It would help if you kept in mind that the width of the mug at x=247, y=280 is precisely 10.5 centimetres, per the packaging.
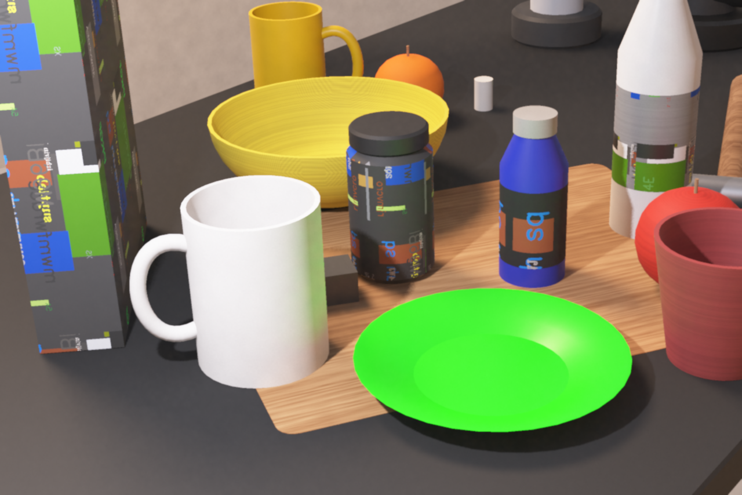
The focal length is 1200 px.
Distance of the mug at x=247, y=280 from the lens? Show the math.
Actual size ≈ 10.5 cm (your figure)
Edges: (130, 289), (324, 277)
Apparent size = √((324 - 130)² + (289 - 277)²) = 194 px
Depth = focal length · actual size / apparent size = 1200 · 10.5 / 194 = 64.9 cm
